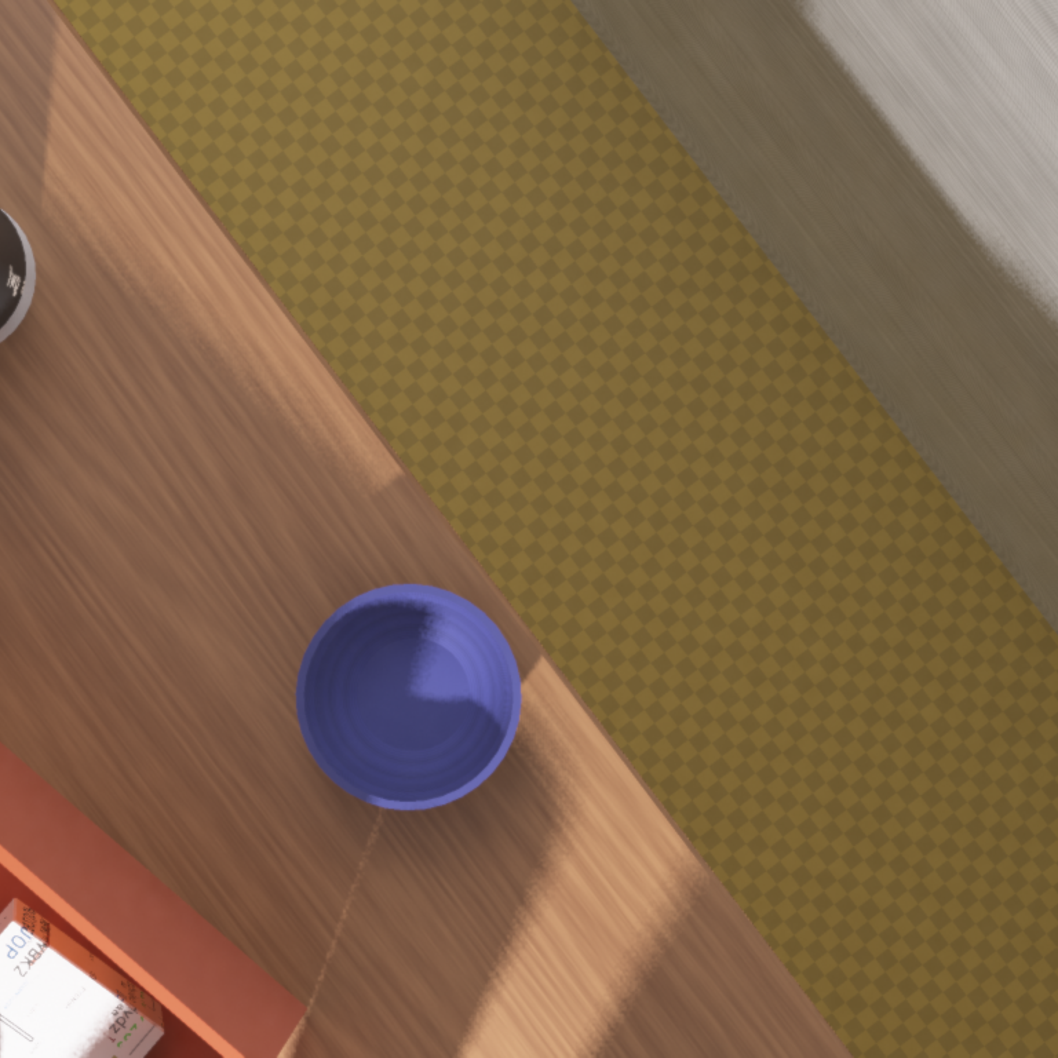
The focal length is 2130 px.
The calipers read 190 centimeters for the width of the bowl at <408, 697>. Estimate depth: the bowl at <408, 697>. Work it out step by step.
190 centimeters can't be right, so I'll go by the picture.
Physical size ≈ 8.2 cm
Opposite edges: (296, 697), (520, 697)
Apparent size = 520 − 296 = 224 px
Depth = focal length × physical size / apparent size = 2130 × 8.2 / 224 = 78.0 cm
